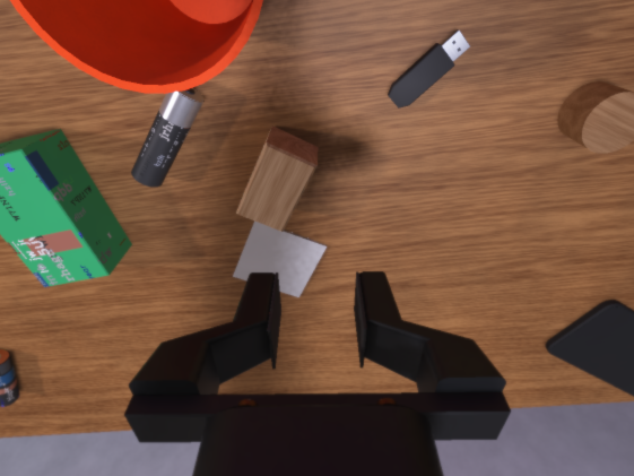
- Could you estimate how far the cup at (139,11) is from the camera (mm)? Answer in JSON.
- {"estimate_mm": 172}
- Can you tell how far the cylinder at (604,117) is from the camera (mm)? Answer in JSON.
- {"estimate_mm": 210}
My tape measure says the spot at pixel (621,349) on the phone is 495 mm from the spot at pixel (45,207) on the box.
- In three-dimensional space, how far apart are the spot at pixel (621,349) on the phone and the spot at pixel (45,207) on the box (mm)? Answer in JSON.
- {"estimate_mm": 495}
